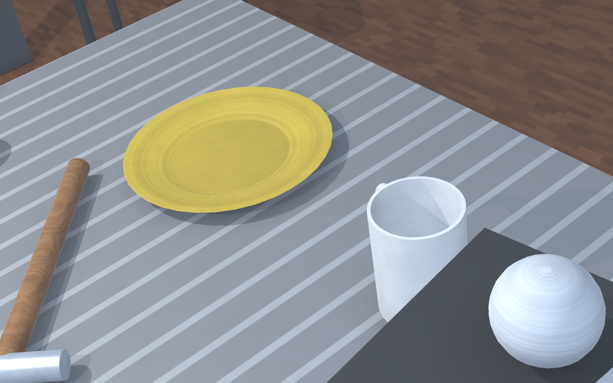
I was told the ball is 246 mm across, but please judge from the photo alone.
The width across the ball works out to 55 mm.
